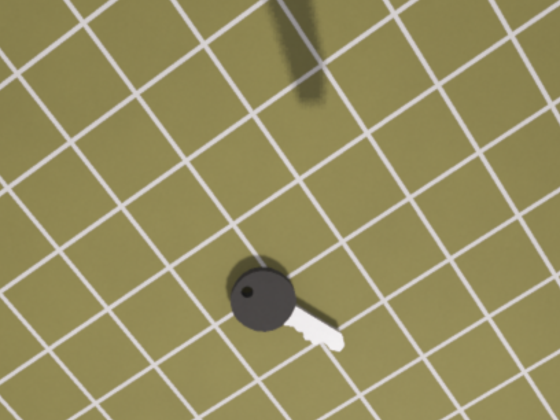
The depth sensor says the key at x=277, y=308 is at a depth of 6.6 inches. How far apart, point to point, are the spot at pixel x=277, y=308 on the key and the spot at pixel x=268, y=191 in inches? 1.3
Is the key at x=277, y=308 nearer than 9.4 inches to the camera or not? yes
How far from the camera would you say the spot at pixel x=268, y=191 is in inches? 6.3
